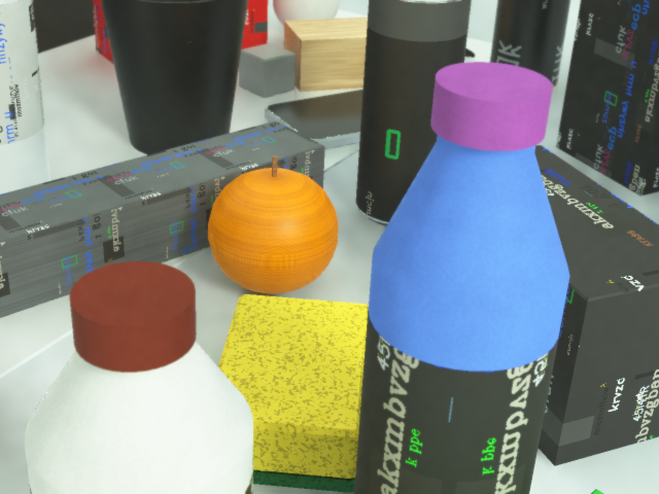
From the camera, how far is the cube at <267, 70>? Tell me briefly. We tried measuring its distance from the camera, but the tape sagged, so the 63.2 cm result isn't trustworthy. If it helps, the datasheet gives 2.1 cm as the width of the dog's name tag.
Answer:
71.9 cm from the camera.
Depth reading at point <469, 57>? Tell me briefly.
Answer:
I'd estimate 83 cm.
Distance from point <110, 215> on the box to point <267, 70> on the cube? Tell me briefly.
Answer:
Roughly 26.7 cm in a straight line.
